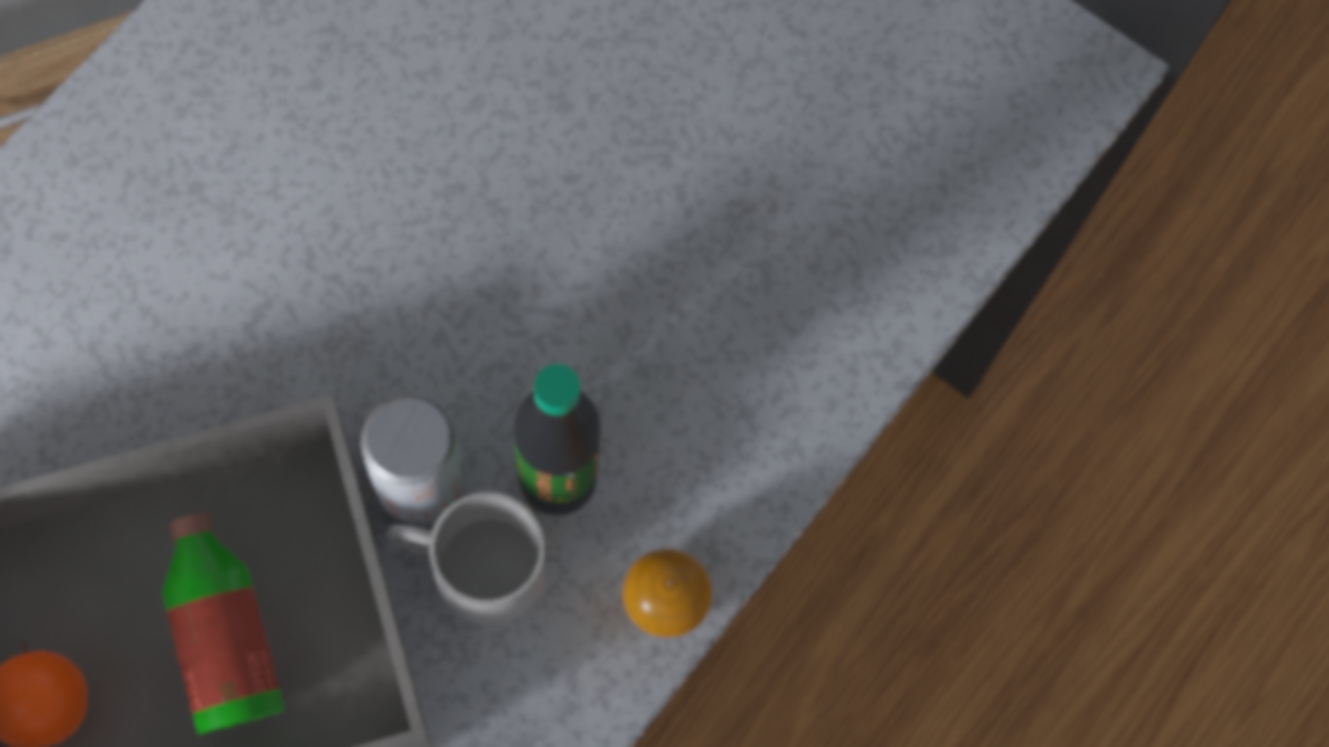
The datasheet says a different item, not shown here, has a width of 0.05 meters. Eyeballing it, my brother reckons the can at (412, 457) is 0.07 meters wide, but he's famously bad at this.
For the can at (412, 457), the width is 0.06 meters.
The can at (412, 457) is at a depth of 1.39 meters.
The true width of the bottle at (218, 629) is 0.06 meters.
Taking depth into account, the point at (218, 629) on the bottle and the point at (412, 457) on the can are 0.18 meters apart.
